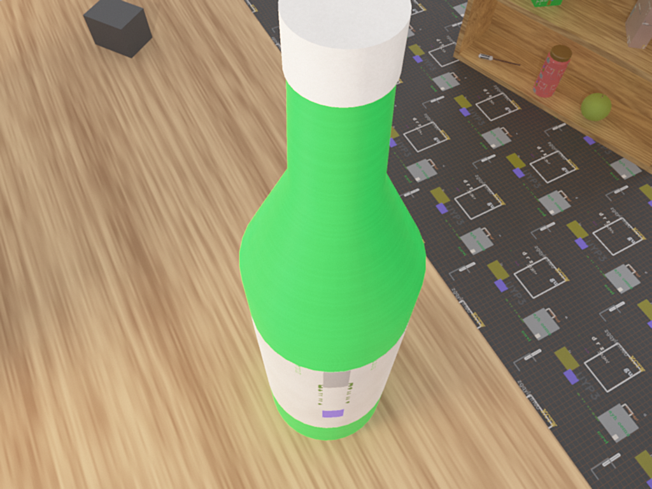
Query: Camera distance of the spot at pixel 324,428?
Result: Roughly 33 centimeters.
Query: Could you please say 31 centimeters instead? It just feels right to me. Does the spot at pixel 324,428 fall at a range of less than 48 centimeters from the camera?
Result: Yes.
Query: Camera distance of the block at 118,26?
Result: Roughly 52 centimeters.
